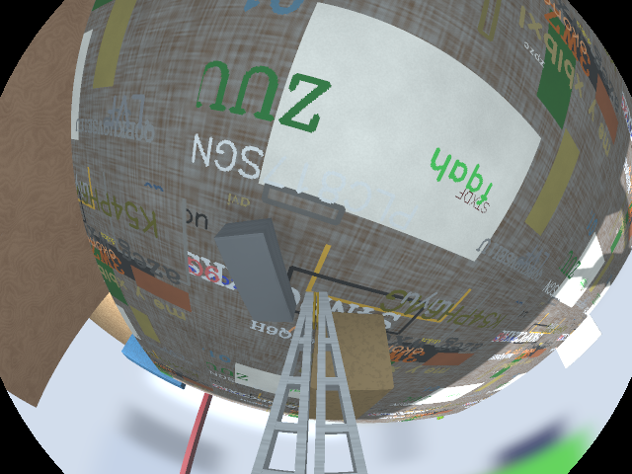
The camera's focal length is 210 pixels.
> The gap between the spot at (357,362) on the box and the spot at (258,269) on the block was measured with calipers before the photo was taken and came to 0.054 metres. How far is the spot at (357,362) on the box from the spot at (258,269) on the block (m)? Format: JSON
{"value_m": 0.054}
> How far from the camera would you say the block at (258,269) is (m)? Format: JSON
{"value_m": 0.072}
